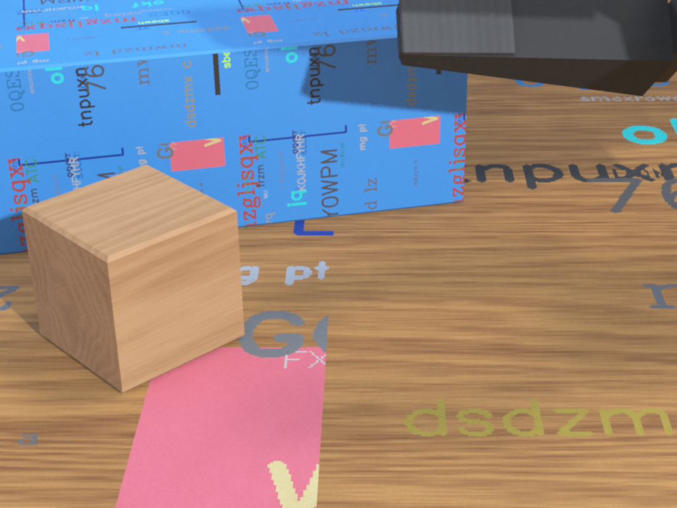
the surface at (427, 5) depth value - 344 mm.
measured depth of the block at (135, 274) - 320 mm.
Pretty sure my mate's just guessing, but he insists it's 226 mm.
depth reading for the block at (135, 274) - 320 mm.
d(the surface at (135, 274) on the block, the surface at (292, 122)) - 99 mm.
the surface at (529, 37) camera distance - 347 mm.
